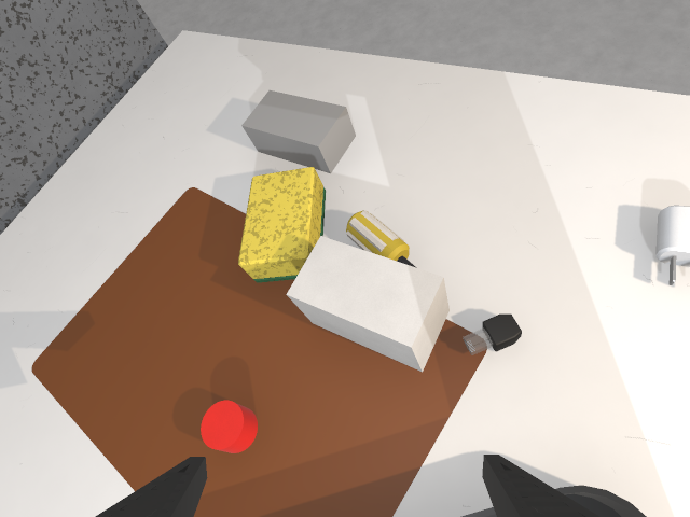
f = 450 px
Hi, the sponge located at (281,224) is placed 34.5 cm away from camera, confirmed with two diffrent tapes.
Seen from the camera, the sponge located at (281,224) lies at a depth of 34.5 cm.
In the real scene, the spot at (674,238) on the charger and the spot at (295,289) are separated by 23.8 cm, point to point.
